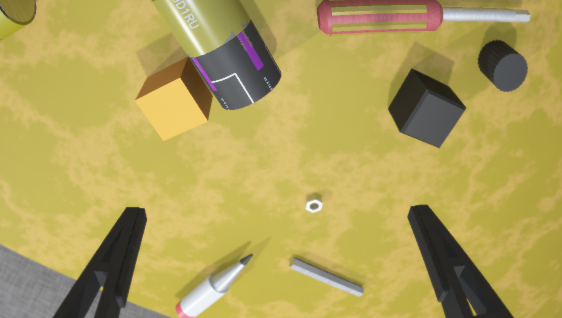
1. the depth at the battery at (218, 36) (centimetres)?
16.3
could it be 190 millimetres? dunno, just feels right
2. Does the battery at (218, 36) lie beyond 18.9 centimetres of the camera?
no
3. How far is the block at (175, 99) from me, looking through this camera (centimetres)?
18.6
